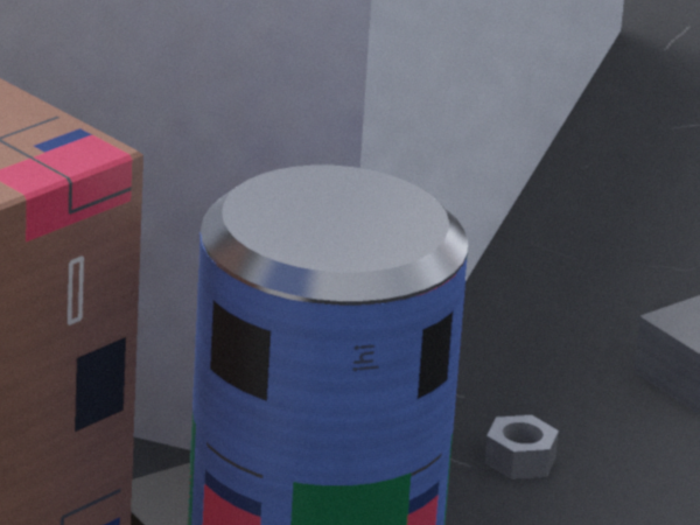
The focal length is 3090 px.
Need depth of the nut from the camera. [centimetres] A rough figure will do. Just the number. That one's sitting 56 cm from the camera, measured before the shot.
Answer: 56
